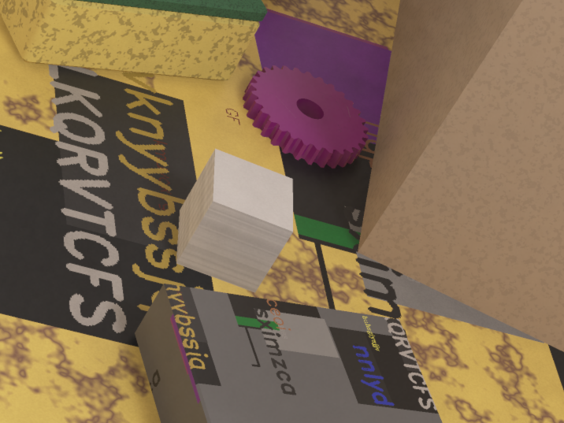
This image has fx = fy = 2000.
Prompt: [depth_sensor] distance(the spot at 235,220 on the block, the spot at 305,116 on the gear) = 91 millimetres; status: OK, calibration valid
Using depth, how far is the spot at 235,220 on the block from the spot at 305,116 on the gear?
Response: 91 millimetres

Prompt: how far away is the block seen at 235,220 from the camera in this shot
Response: 538 millimetres

